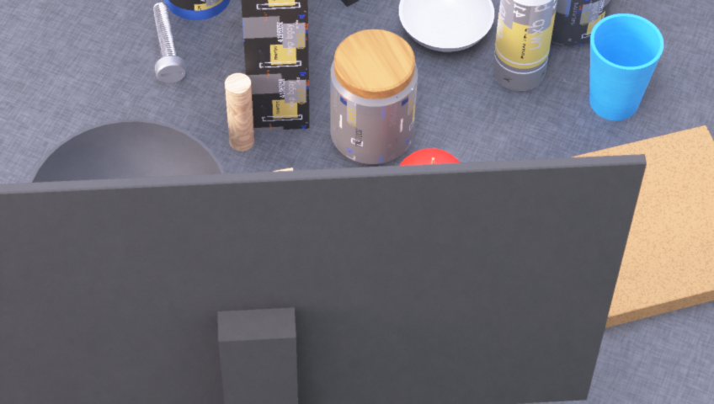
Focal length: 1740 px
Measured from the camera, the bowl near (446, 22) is 177 cm away.
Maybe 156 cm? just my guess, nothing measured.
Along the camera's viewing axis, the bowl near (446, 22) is 177 cm out.
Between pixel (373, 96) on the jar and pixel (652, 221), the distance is 28 cm.
